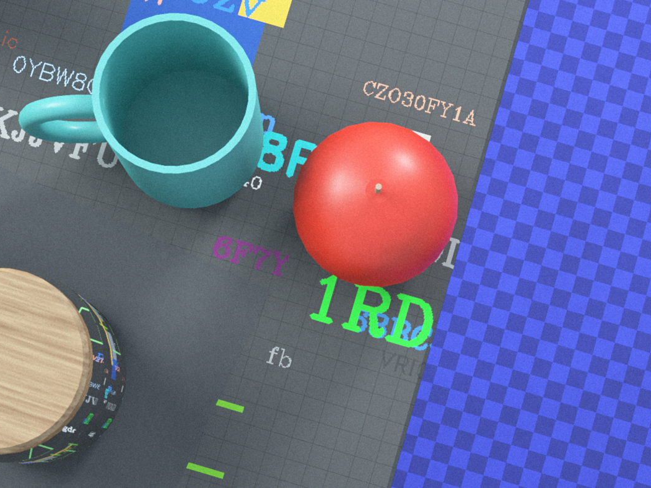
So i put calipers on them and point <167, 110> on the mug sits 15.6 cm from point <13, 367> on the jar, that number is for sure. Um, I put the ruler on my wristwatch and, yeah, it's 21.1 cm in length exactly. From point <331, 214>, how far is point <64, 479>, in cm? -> 16.3
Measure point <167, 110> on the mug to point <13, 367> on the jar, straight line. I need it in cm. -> 15.6
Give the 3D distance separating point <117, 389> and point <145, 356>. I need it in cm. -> 3.1
